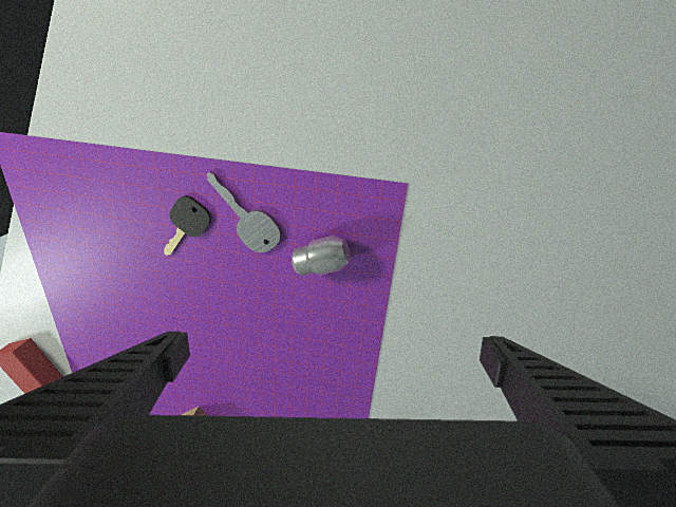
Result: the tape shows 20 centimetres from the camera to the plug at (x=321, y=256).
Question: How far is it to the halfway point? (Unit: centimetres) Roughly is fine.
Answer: 10 centimetres

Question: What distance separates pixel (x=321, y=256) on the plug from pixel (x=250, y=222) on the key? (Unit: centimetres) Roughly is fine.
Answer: 5 centimetres

